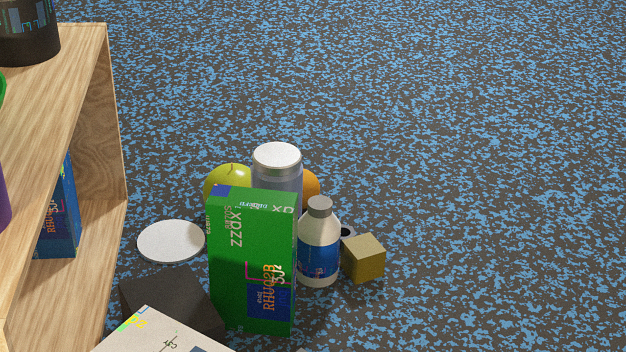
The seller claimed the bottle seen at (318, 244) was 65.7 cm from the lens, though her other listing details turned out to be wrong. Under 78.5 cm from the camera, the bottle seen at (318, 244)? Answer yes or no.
No.
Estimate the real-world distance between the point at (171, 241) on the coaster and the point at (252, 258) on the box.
22.8 cm.
